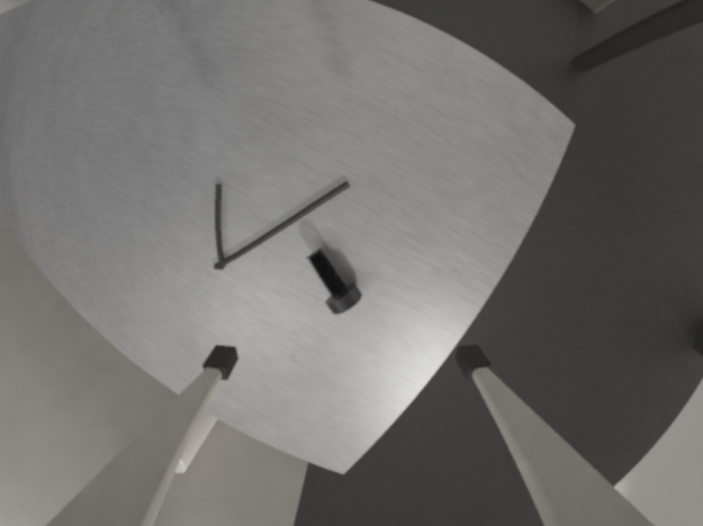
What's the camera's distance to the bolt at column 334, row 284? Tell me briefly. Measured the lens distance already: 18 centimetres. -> It's 18 centimetres.
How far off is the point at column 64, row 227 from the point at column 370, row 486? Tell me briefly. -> 171.1 centimetres
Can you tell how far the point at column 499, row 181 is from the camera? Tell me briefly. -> 17.2 centimetres.
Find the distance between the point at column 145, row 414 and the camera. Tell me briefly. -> 33.7 centimetres.
